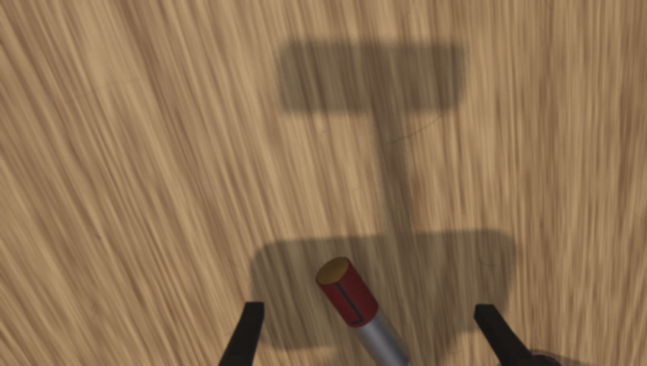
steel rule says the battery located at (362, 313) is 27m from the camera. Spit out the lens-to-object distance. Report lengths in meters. About 0.175m, going by the photo. Is 27m a typo?
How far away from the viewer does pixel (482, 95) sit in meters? Approx. 0.171m
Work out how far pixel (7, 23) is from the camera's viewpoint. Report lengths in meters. Approx. 0.132m
